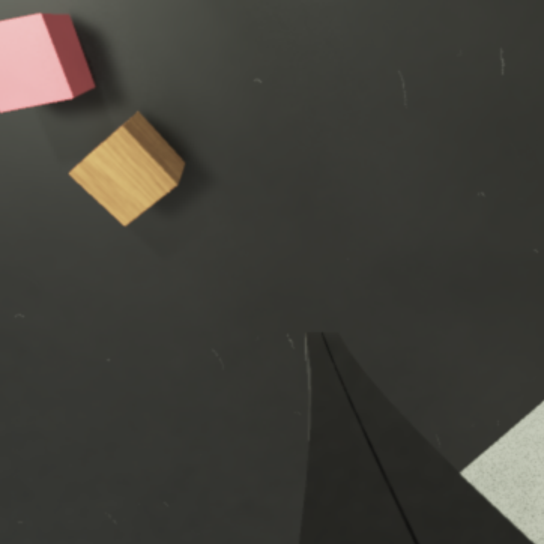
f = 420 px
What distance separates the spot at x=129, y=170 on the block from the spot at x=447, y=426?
36.7 centimeters
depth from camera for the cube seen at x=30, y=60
18.7 centimeters
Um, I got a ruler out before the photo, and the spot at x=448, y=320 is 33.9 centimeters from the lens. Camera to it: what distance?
33.9 centimeters
